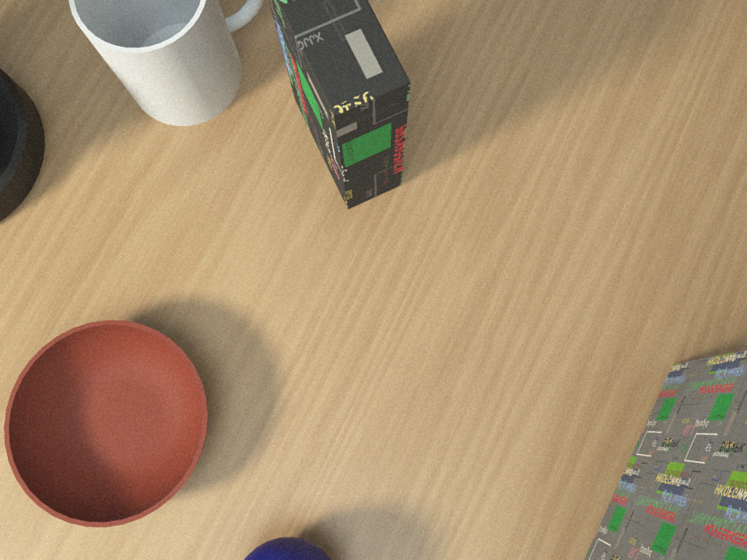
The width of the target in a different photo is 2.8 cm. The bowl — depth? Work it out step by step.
Actual size ≈ 12.5 cm
Opposite edges: (32, 358), (179, 489)
Size in the image = √((179 - 32)² + (489 - 358)²) = 197 px
Focal length ≈ 730 px
Depth = focal length × actual size / size in the image = 730 × 12.5 / 197 = 46.3 cm
